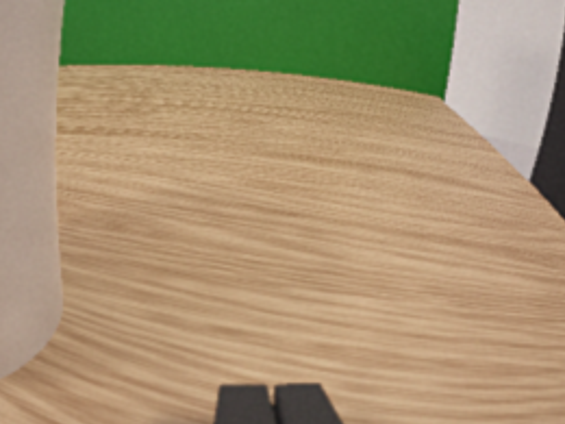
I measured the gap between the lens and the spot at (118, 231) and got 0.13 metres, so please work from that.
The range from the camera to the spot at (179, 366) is 0.08 metres.
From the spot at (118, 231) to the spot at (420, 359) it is 0.1 metres.
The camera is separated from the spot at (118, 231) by 0.13 metres.
